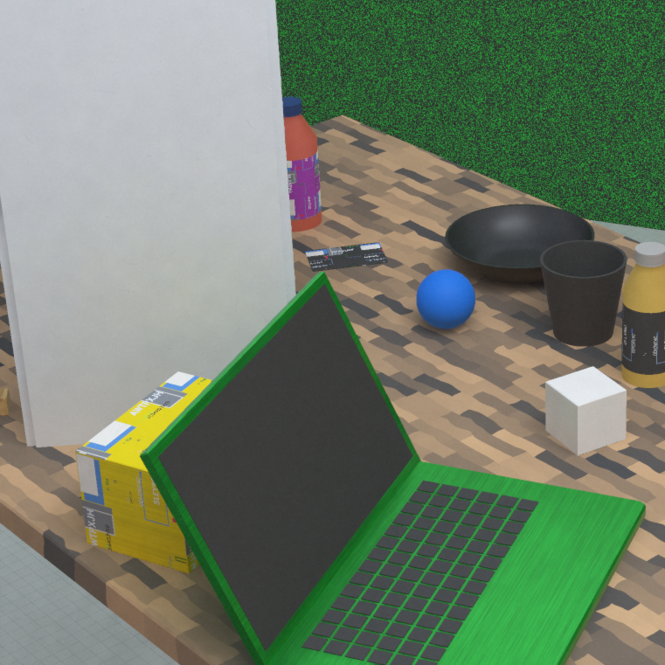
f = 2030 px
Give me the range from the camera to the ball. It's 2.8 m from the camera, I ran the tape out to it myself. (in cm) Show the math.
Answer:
Depth = 280.0 cm (from the question)
There's nothing to calculate: the depth is 280.0 cm.
